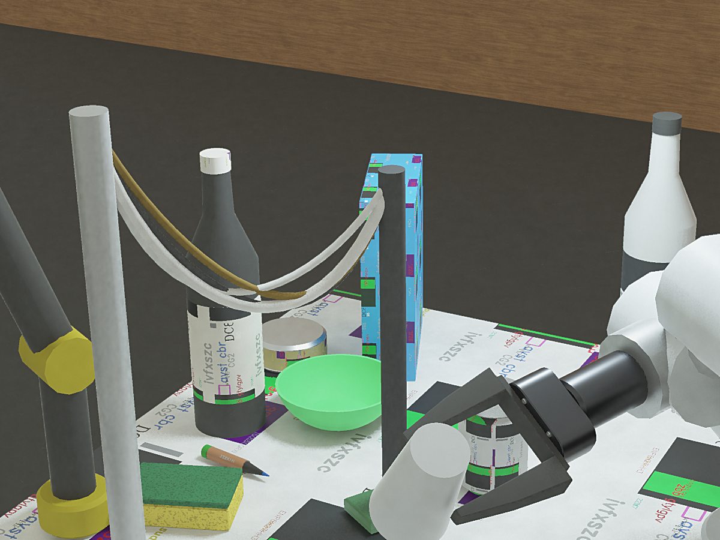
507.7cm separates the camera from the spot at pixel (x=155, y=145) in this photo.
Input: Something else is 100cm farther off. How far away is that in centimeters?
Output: Going by the figure you gave, it's 607.7cm.
